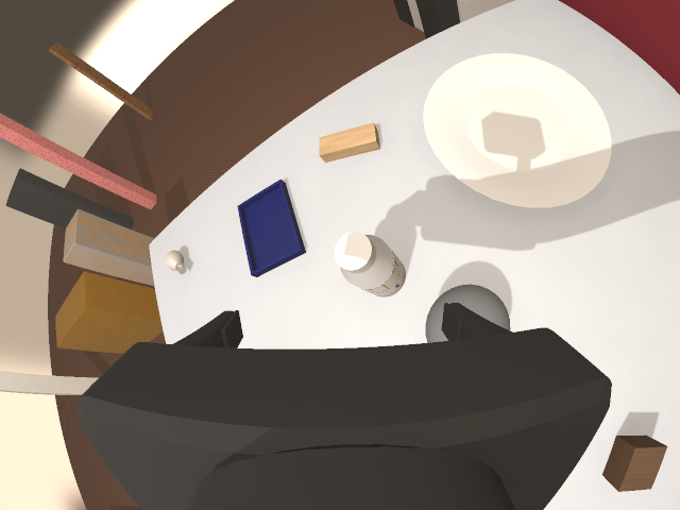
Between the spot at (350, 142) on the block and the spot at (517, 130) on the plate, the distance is 207 mm.
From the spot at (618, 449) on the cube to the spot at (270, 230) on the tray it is 483 mm.
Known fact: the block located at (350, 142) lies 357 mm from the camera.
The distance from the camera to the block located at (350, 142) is 357 mm.
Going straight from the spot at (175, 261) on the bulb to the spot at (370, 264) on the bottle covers 336 mm.
